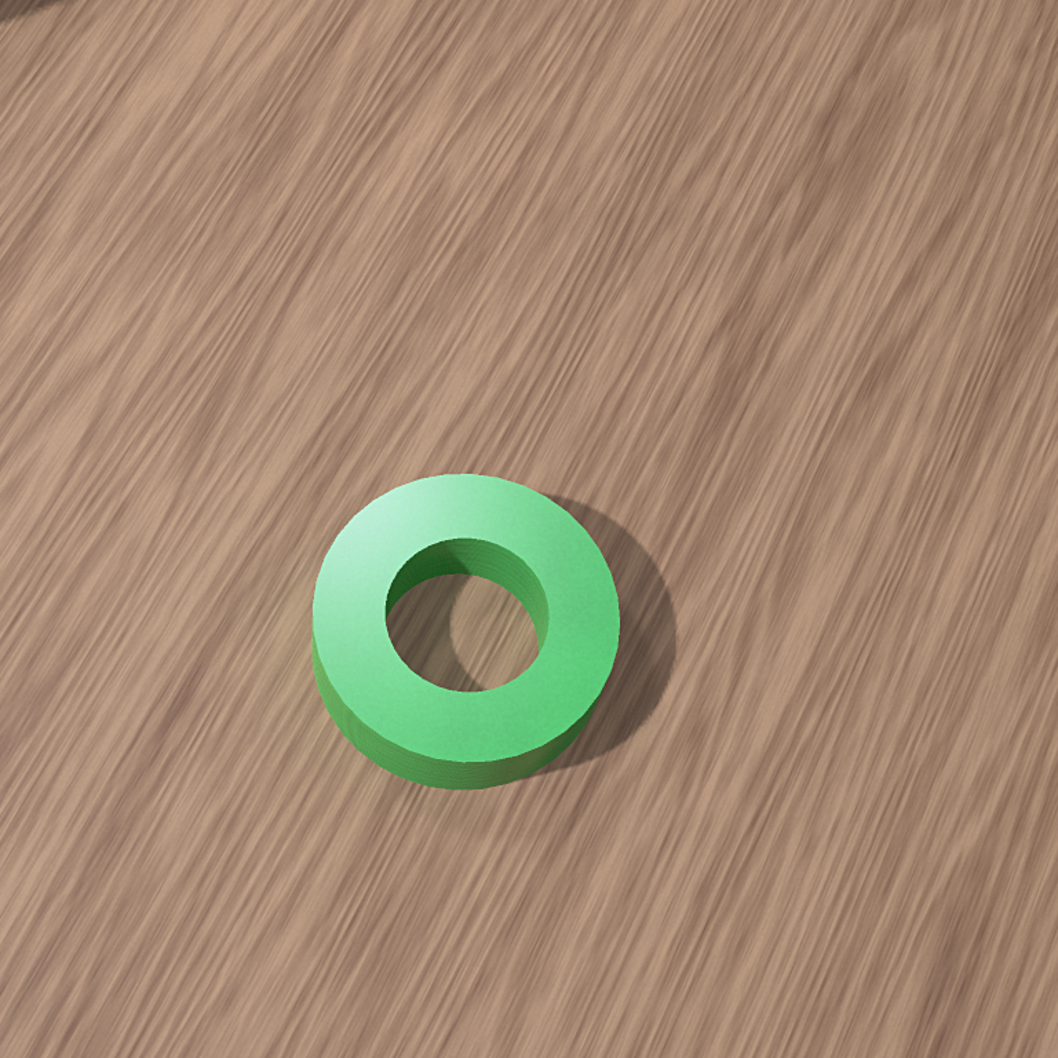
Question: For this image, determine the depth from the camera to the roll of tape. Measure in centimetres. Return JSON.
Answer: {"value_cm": 41.9}

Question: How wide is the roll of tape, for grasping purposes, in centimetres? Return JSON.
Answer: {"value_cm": 5.9}

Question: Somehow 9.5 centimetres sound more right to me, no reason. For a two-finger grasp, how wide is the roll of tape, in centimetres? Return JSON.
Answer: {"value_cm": 5.9}

